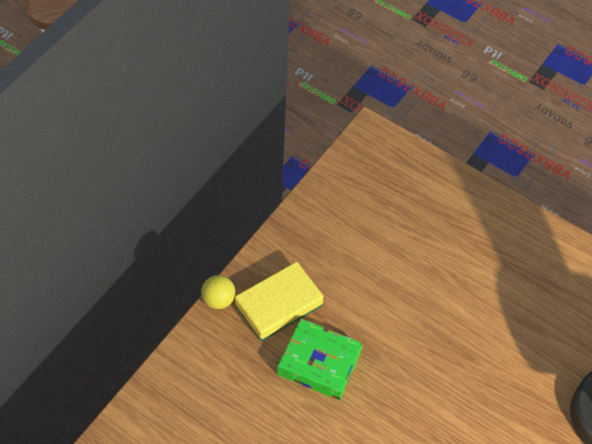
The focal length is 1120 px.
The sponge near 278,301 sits 1.41 metres from the camera.
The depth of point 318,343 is 1.38 metres.
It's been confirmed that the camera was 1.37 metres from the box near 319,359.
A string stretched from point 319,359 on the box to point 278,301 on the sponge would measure 0.1 metres.
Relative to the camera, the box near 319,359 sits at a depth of 1.37 metres.
